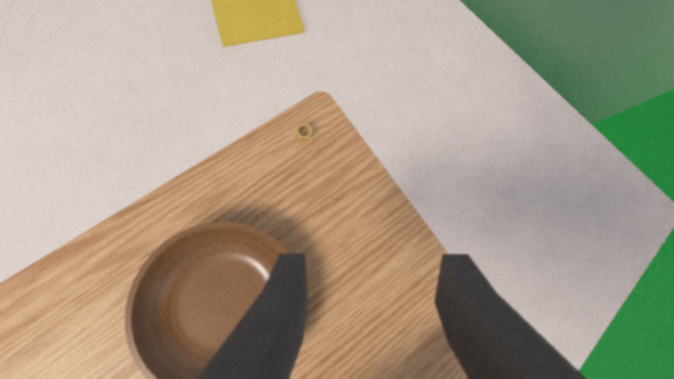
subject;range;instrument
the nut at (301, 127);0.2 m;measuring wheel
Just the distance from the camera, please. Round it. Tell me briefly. The stated value is 0.2 m.
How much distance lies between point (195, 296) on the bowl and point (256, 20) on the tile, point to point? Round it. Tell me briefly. Straight line: 0.17 m.
